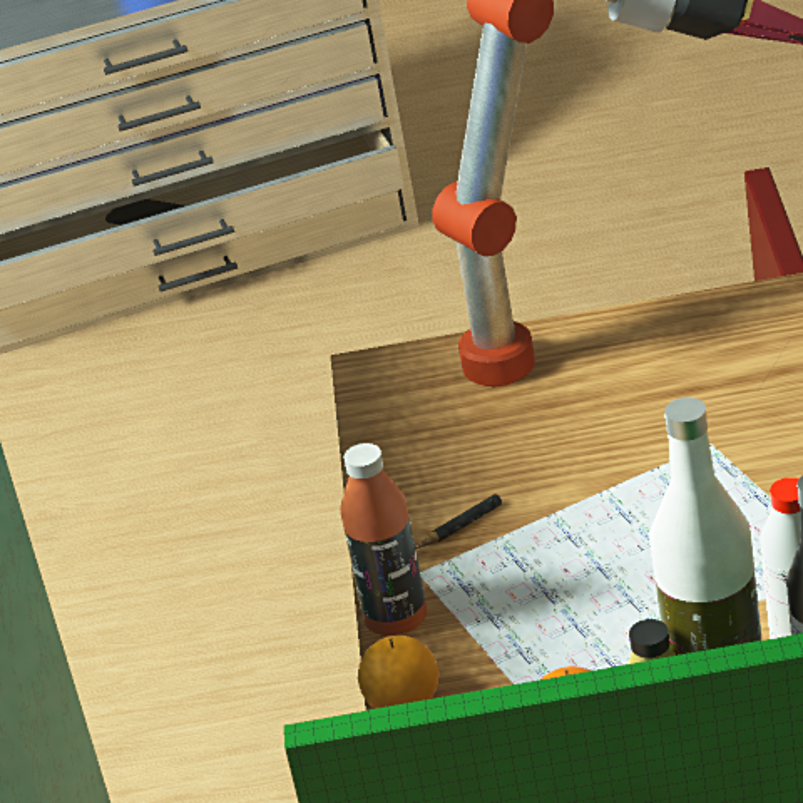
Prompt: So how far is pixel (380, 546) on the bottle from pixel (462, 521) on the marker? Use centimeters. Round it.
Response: approx 17 centimetres

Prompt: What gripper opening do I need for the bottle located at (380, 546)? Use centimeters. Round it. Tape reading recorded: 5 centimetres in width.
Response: No need to estimate: it's 5 centimetres.

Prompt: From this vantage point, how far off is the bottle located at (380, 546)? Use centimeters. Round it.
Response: Depth: 205 centimetres.

